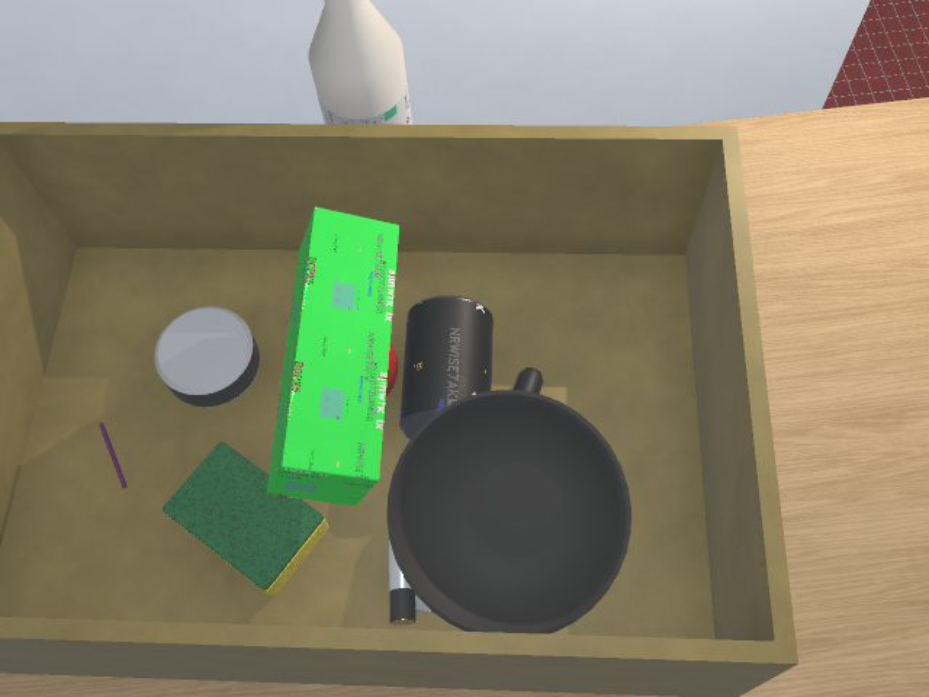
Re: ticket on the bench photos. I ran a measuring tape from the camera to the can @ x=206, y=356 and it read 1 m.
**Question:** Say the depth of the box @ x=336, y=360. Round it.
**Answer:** About 0.83 m

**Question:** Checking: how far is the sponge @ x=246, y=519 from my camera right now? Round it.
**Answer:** About 0.92 m

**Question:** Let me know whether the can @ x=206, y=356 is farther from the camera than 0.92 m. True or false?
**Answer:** True

